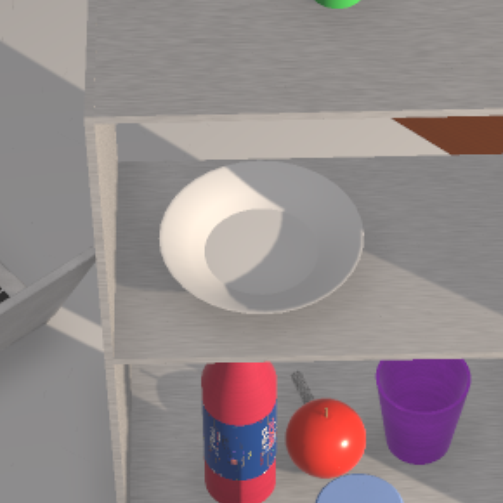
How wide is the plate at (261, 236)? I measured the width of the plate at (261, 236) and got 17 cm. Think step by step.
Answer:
Physical size = 17.0 cm (as stated)
There's nothing to calculate: the width is 17.0 cm.
